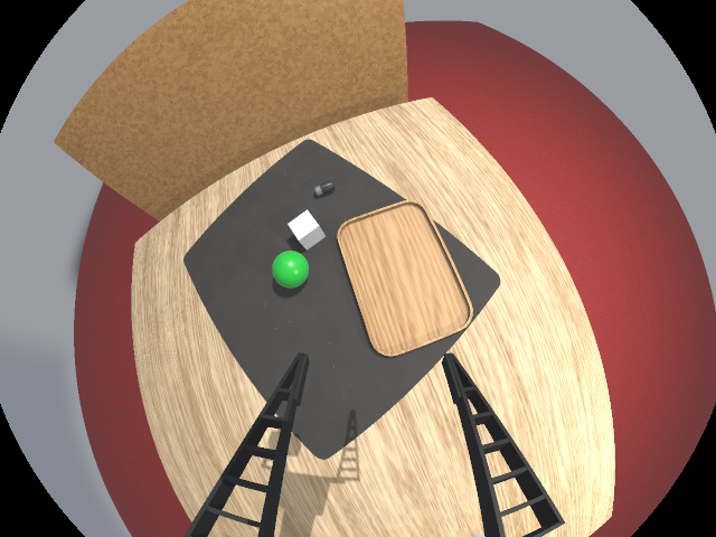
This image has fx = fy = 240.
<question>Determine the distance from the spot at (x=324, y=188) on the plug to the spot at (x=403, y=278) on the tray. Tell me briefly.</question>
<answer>Somewhere around 0.22m.</answer>
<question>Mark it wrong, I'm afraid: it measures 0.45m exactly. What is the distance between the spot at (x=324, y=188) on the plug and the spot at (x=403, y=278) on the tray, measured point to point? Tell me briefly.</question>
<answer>0.45m</answer>
